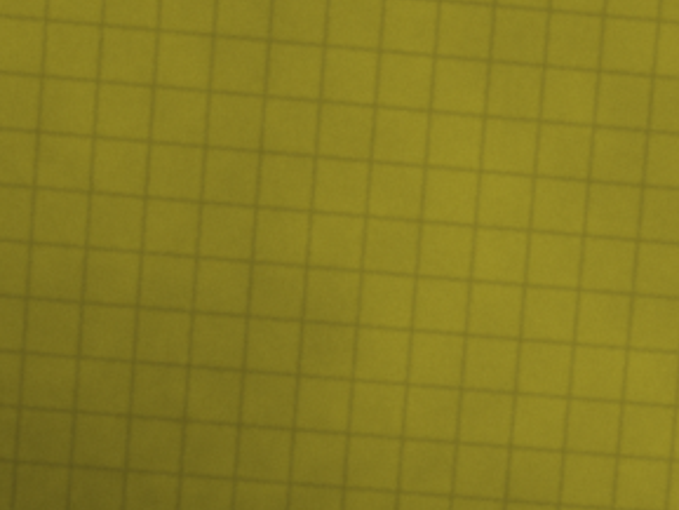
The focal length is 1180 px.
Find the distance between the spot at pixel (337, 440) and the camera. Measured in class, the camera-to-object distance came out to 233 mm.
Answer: 233 mm
